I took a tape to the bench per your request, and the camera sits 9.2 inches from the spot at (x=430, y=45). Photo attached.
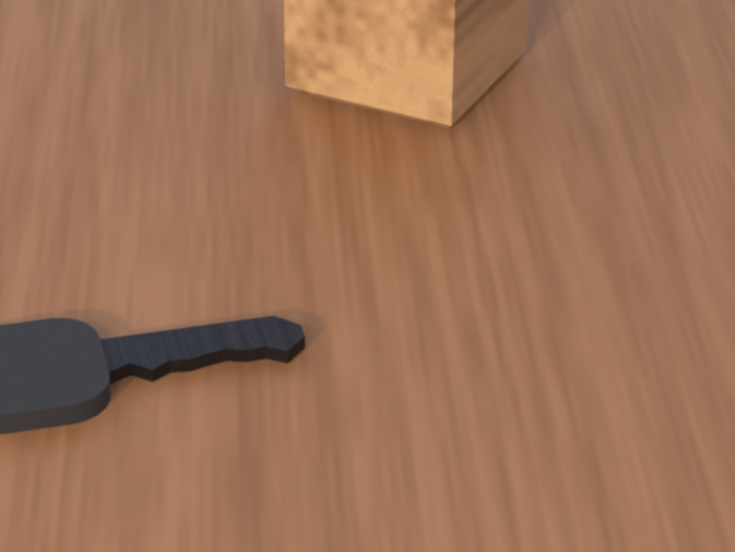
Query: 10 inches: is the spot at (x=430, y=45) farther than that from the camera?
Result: no
